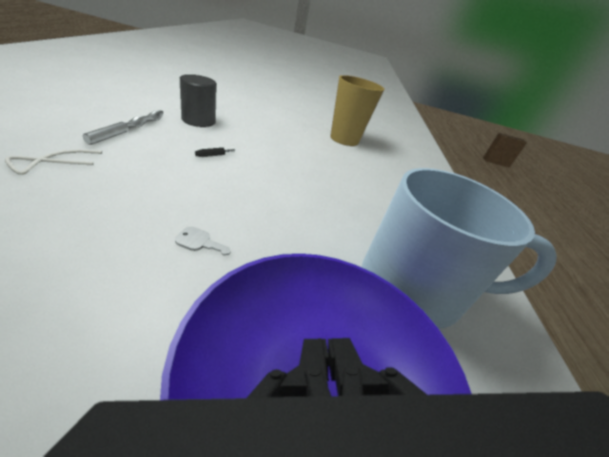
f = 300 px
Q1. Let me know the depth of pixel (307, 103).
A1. 57.6cm.

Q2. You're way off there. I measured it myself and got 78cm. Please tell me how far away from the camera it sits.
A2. 78cm.

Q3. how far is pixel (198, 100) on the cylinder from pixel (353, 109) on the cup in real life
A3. 27.5cm.

